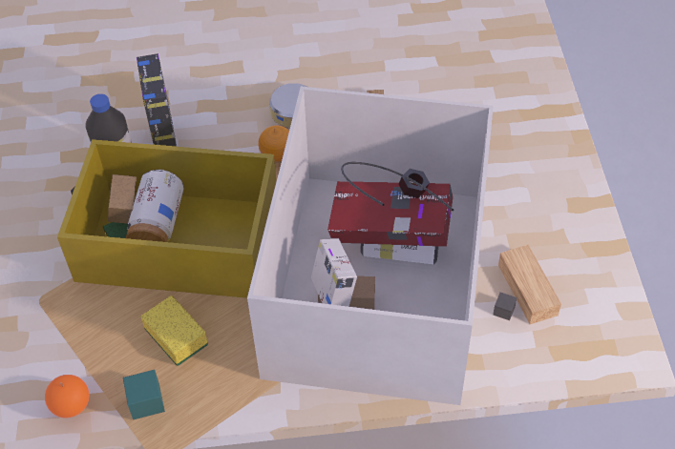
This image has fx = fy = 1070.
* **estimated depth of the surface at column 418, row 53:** 2.02 meters
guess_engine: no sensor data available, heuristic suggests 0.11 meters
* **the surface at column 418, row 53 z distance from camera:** 2.02 meters
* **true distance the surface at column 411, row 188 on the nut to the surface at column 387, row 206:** 0.05 meters
